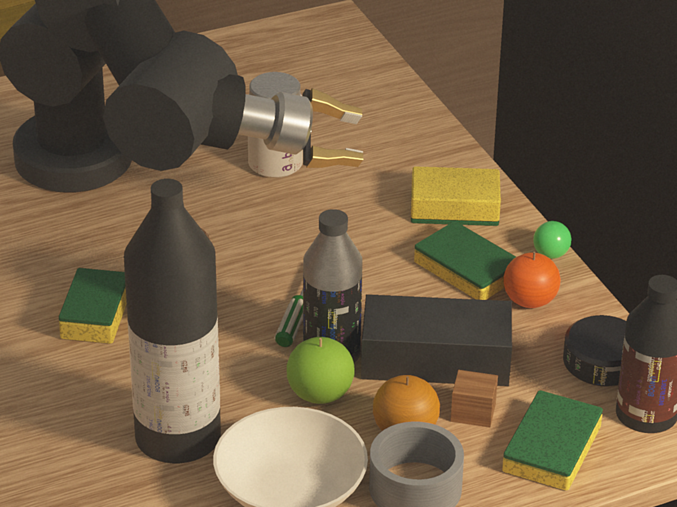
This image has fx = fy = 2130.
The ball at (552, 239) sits 2.4 m from the camera.
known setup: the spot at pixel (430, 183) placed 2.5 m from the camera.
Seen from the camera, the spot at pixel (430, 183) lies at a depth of 2.5 m.
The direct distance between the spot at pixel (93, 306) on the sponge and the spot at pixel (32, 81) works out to 0.3 m.
